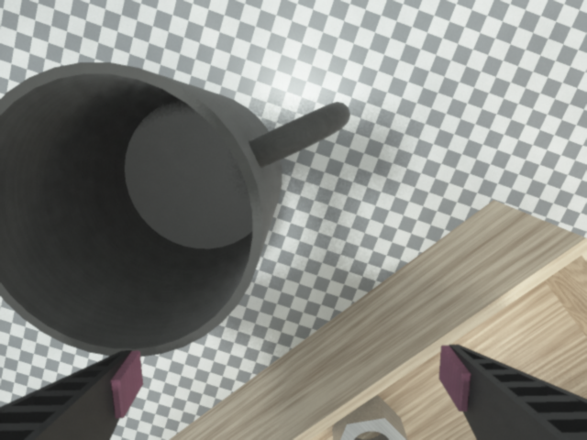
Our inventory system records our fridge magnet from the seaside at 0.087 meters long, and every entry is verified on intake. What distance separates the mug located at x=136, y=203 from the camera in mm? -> Roughly 227 mm
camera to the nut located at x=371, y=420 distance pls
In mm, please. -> Roughly 234 mm
